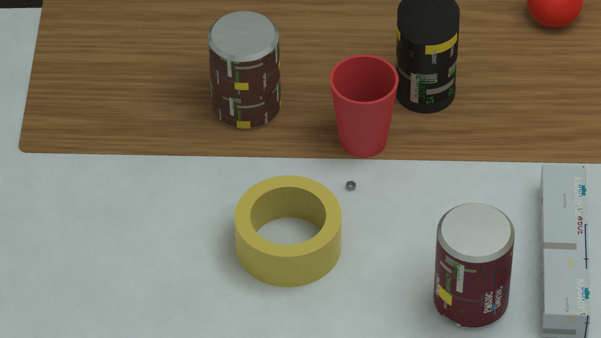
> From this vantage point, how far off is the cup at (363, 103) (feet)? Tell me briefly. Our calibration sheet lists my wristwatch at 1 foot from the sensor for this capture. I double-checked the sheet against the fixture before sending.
Along the camera's viewing axis, the cup at (363, 103) is 7.1 feet out.
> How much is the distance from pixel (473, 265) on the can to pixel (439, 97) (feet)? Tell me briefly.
Pixel (473, 265) on the can and pixel (439, 97) are 1 foot apart.
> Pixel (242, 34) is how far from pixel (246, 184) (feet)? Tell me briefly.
The straight-line distance between pixel (246, 184) and pixel (242, 34) is 0.5 feet.
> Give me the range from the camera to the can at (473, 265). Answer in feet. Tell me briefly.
The depth of the can at (473, 265) is 6.6 feet.
